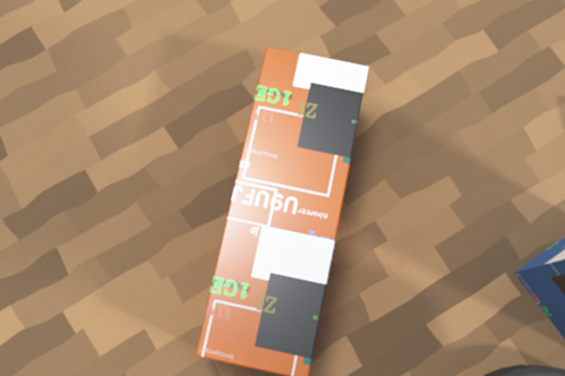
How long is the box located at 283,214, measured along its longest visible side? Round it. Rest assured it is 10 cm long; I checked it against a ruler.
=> 10 cm.
